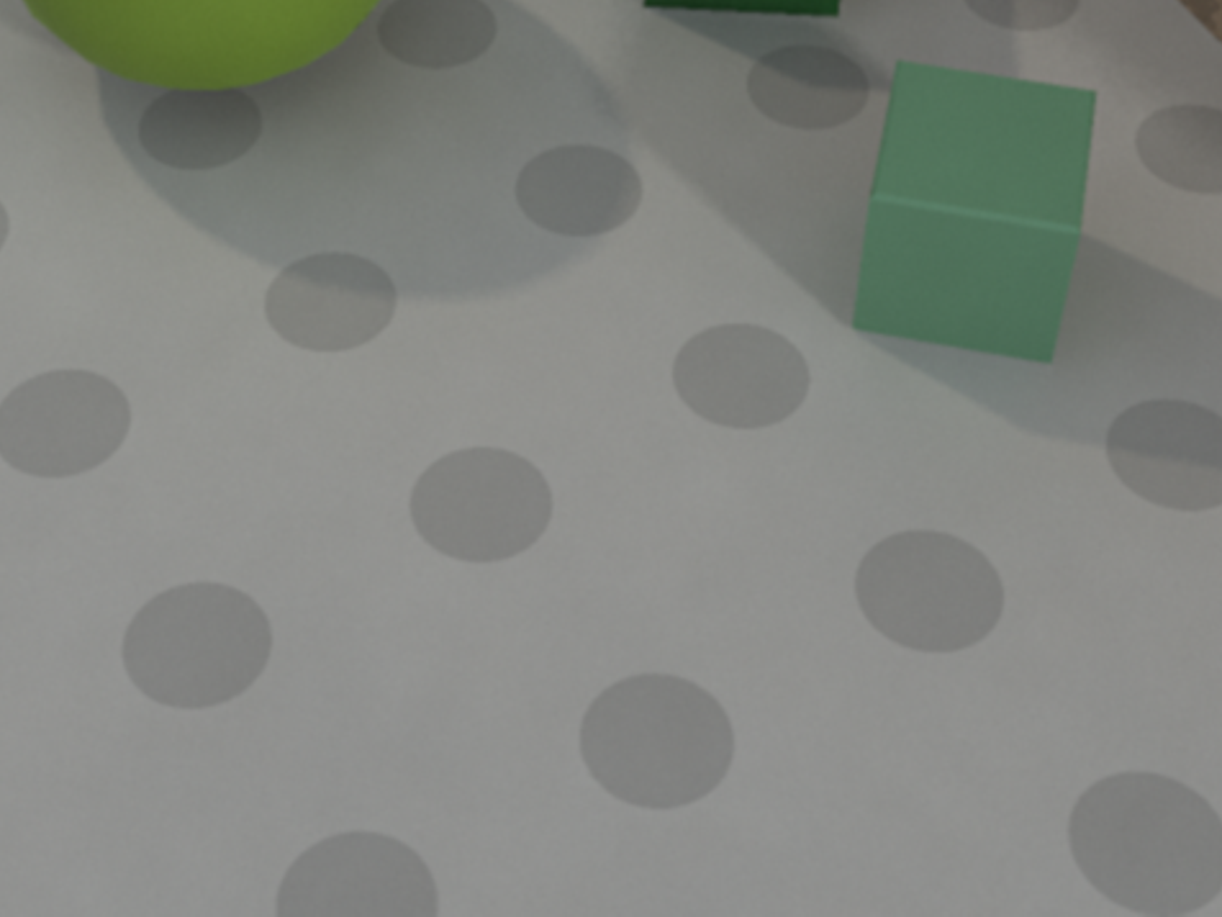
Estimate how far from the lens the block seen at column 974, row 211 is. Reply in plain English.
Along the camera's viewing axis, the block seen at column 974, row 211 is 311 mm out.
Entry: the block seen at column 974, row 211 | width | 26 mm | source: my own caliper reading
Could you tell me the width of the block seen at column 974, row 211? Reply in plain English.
The span of the block seen at column 974, row 211 from edge to edge is 26 mm.
